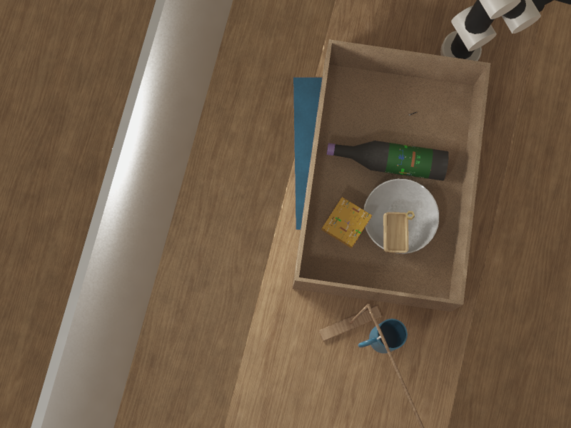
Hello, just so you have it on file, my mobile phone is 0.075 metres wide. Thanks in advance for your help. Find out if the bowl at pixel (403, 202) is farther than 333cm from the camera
no
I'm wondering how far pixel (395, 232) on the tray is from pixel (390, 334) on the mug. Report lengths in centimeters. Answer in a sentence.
They're about 33cm apart.
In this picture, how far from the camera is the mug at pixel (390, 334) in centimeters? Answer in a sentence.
It's roughly 256cm from the lens.
